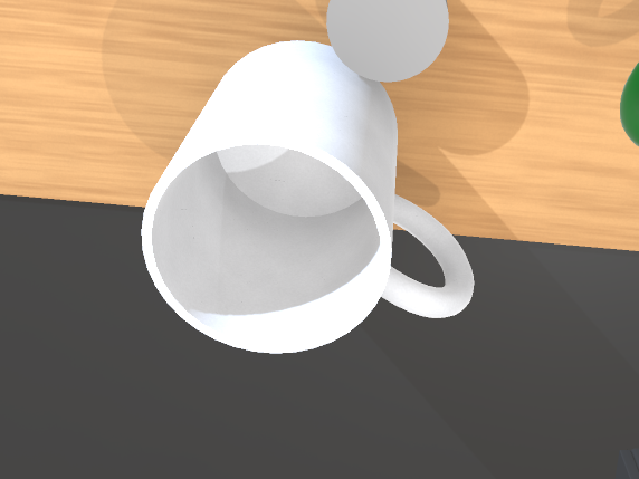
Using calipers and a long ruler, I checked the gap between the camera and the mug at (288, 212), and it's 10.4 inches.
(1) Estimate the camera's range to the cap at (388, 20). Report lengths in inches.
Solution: 8.7 inches
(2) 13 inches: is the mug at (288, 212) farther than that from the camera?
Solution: No
